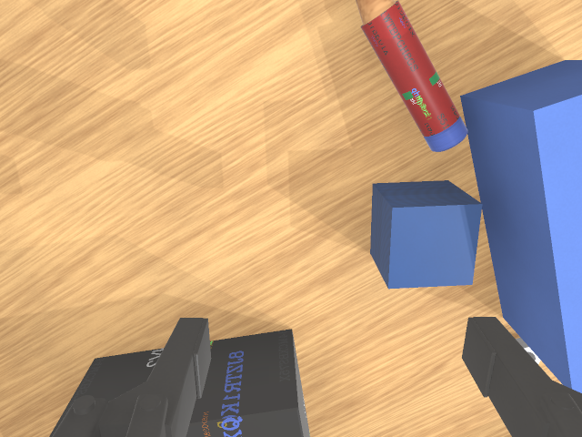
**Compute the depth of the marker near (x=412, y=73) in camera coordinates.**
Approximately 17.6 centimetres.

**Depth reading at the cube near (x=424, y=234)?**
It's about 17.9 centimetres away.

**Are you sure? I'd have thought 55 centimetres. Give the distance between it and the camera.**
About 17.9 centimetres from the camera.

